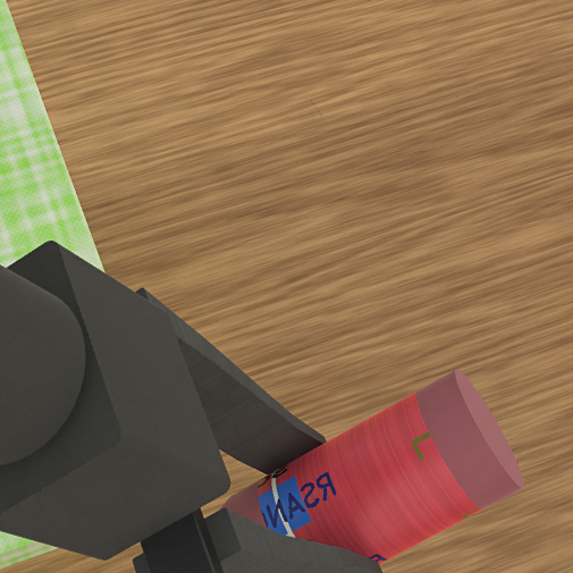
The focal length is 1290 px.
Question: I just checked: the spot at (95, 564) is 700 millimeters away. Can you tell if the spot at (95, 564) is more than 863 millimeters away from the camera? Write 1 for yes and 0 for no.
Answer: 0

